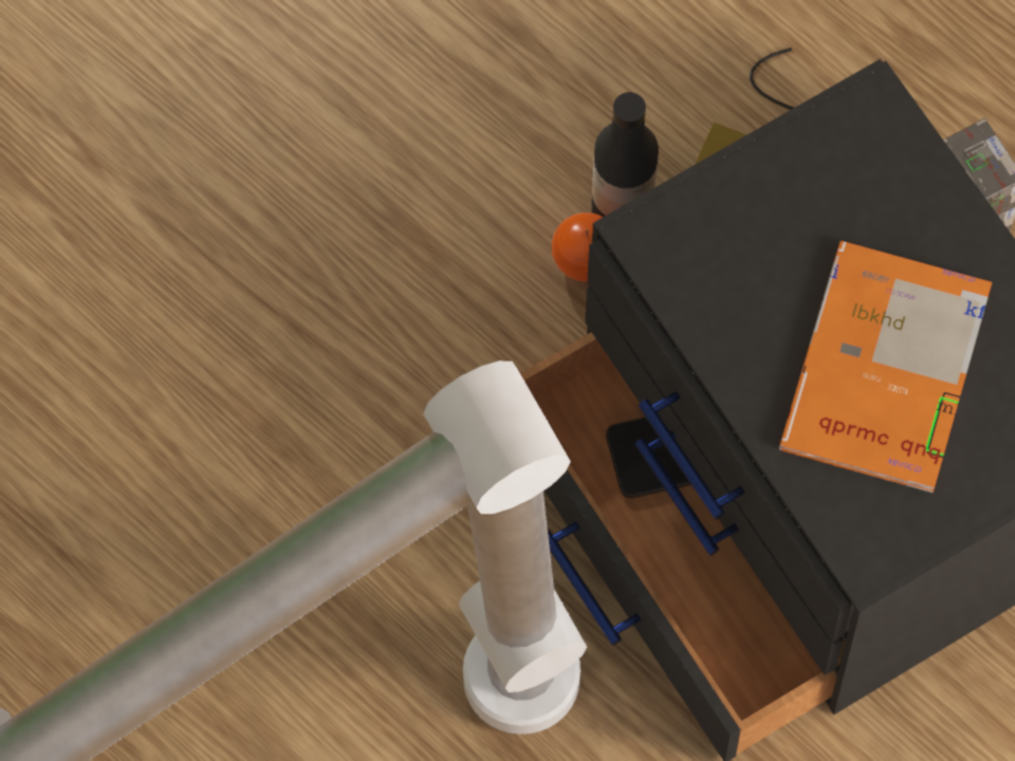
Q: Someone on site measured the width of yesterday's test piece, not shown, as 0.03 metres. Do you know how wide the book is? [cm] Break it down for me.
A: Distance from the camera: about 372.2 cm
Opposite edges: (810, 345), (962, 387)
Size in the image = sqrt((962 - 810)^2 + (387 - 345)^2) = 158 px
Focal length: about 4270 px
Actual size = distance from the camera * size in the image / focal length = 372.2 * 158 / 4270 = 13.8 cm
